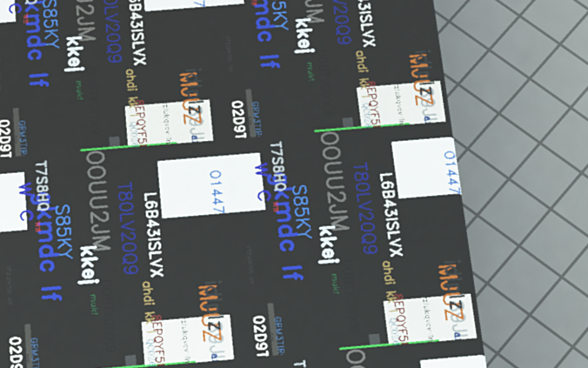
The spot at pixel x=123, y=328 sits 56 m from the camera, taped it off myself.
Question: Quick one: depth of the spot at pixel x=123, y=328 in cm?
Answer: 56 m can't be right. It looks like about 56 cm.

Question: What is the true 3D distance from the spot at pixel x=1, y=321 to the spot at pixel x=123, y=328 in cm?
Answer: 3 cm

